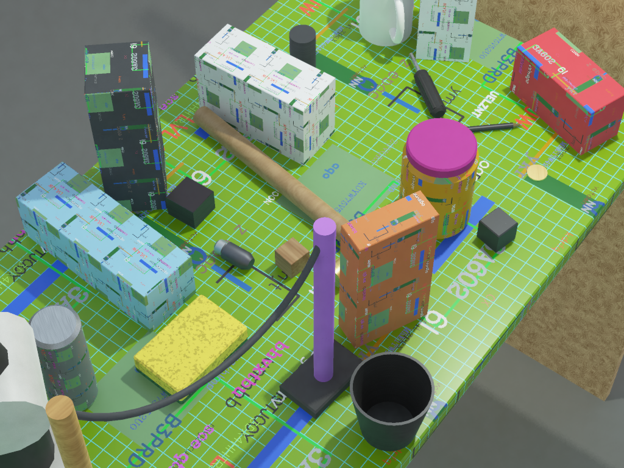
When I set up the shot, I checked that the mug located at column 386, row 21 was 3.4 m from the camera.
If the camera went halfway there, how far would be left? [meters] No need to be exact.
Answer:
1.7 m.
